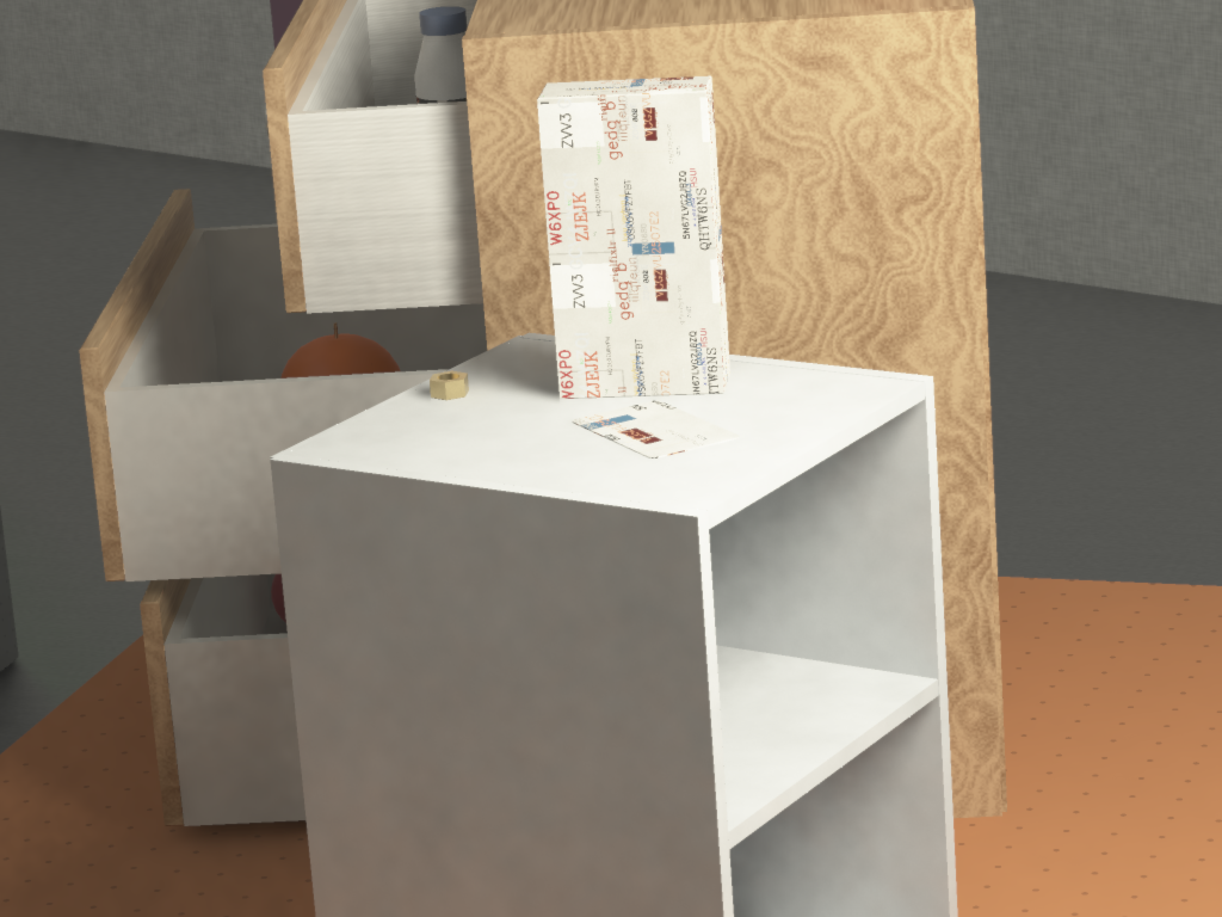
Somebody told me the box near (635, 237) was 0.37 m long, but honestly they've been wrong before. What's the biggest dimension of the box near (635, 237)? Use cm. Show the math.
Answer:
Depth: about 208.8 cm
Endpoints: (624, 80), (643, 395)
Apparent size = sqrt((643 - 624)^2 + (395 - 80)^2) = 316 px
Focal length: about 3920 px
Real size = depth * apparent size / focal length = 208.8 * 316 / 3920 = 16.8 cm
